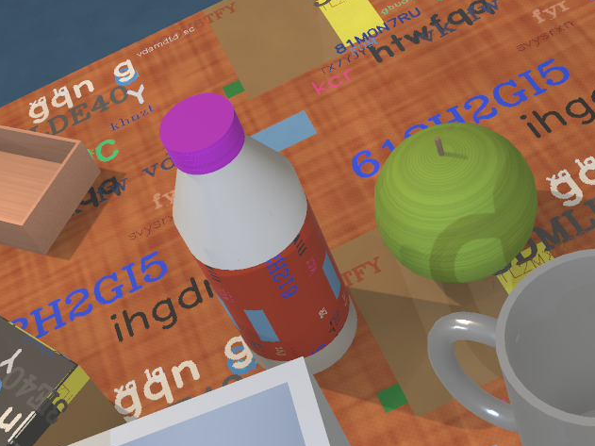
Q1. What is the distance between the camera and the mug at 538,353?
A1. 40cm from the camera.

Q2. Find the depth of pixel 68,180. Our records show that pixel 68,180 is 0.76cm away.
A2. It looks closer to 60.5cm, so I'd double-check that 0.76cm.

